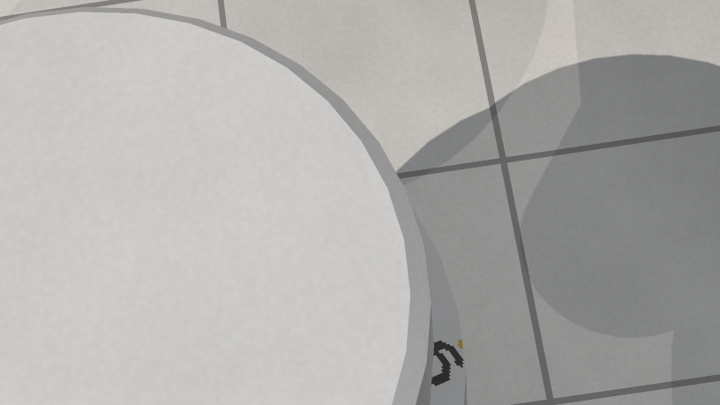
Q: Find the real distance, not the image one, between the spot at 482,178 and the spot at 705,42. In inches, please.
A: Somewhere around 2.1 inches.
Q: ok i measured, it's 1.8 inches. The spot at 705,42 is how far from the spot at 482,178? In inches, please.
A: Using the given value, 1.8 inches.
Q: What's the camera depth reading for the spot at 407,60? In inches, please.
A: The depth is 12.3 inches.
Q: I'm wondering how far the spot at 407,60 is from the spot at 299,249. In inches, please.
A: I get 6 inches.
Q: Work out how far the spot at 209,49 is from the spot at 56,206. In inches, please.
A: I get 0.8 inches.
